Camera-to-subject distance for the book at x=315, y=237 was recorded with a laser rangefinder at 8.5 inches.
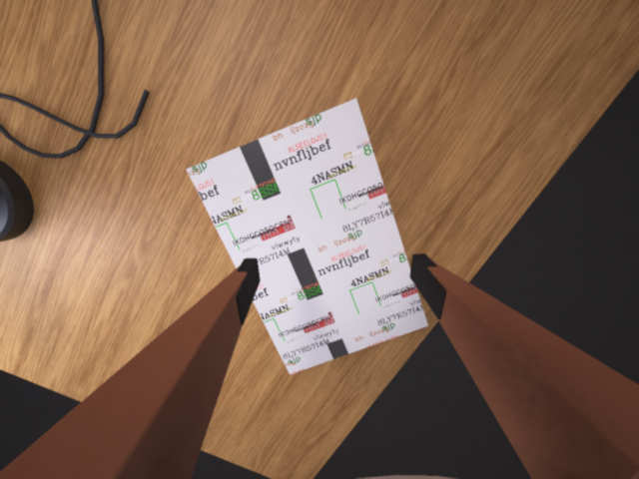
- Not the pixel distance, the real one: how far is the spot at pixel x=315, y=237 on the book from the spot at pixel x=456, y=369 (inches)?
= 42.7
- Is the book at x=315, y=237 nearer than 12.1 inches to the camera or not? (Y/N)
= Y
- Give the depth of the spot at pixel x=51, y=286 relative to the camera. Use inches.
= 10
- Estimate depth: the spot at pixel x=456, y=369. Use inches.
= 38.7
